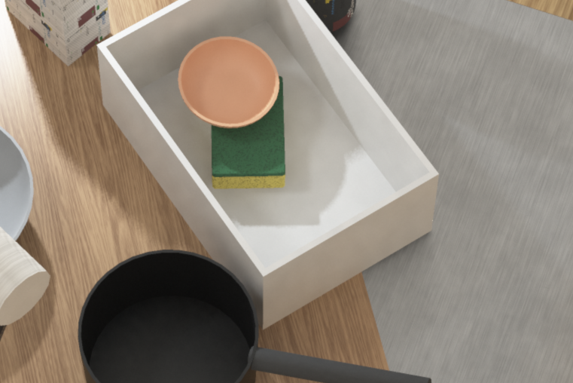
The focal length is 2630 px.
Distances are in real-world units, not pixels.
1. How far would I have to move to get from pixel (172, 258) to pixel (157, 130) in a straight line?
about 0.13 m
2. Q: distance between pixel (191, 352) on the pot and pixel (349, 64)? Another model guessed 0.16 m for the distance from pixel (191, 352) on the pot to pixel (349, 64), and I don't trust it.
about 0.32 m
